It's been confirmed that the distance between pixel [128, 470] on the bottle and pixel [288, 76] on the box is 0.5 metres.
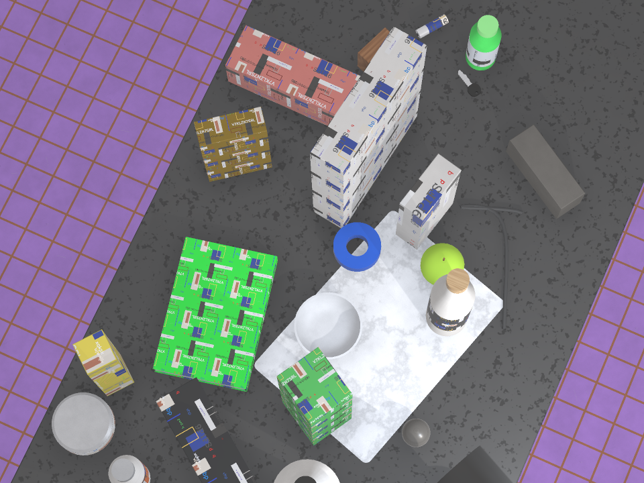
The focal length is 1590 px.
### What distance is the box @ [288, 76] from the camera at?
Roughly 1.88 metres

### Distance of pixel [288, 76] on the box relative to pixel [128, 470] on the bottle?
0.5 metres

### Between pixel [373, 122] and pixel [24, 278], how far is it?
Roughly 1.03 metres

